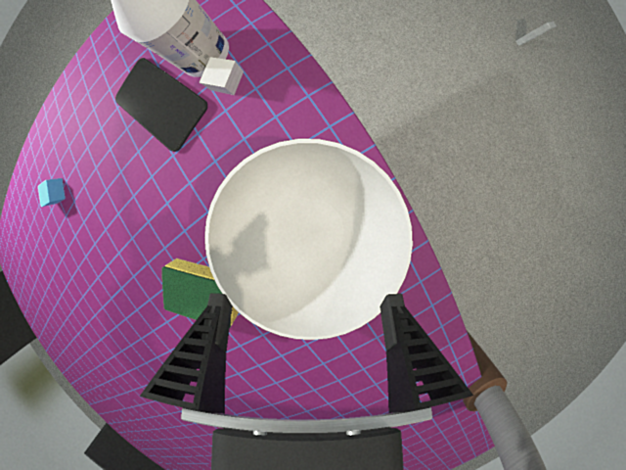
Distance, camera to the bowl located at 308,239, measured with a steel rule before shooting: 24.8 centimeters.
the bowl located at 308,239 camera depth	24.8 centimeters
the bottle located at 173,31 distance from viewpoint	12.6 centimeters
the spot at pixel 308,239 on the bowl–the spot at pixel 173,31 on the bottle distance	22.2 centimeters
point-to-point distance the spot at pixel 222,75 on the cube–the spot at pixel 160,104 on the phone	8.6 centimeters
